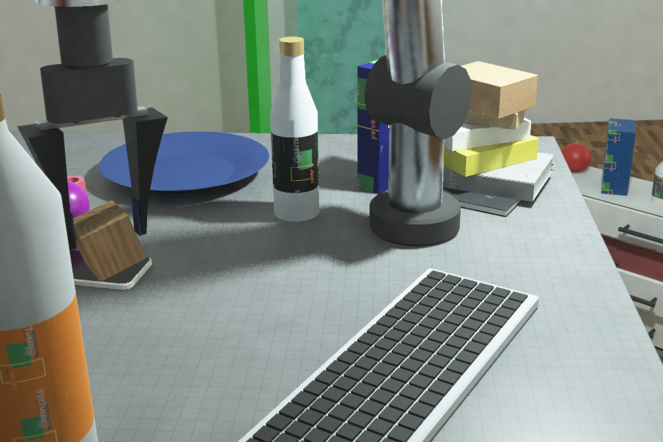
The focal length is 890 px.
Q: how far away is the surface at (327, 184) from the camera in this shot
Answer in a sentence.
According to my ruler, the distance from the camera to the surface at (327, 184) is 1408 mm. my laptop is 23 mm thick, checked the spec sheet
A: The surface at (327, 184) has a depth from the camera of 1408 mm.
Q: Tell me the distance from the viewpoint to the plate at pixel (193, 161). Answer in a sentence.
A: Relative to the camera, the plate at pixel (193, 161) sits at a depth of 1492 mm.
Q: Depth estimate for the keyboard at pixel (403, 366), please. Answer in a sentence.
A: Relative to the camera, the keyboard at pixel (403, 366) sits at a depth of 910 mm.
